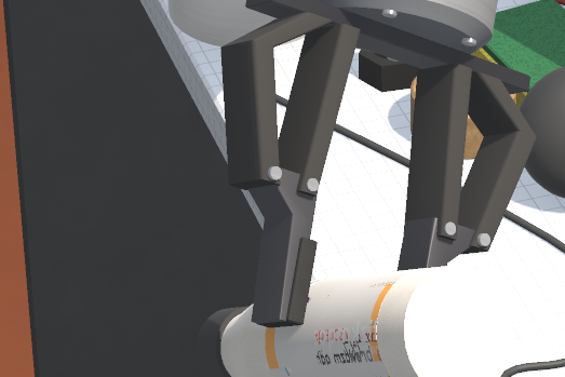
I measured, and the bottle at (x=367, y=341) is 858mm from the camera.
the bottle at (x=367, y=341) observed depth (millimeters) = 858
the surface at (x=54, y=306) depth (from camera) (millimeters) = 2045
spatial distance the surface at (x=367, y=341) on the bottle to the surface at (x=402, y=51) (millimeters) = 100
